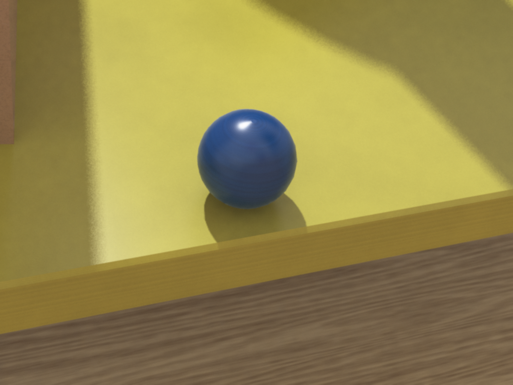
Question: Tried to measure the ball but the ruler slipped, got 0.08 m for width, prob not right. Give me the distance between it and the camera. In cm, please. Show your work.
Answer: Actual size ≈ 3.9 cm
Edge pixels: (202, 181), (291, 137)
Apparent size = √((291 − 202)² + (181 − 137)²) = 99 px
Focal length ≈ 1040 px
Distance from the camera = focal length × actual size ÷ apparent size = 1040 × 3.9 ÷ 99 = 41.0 cm
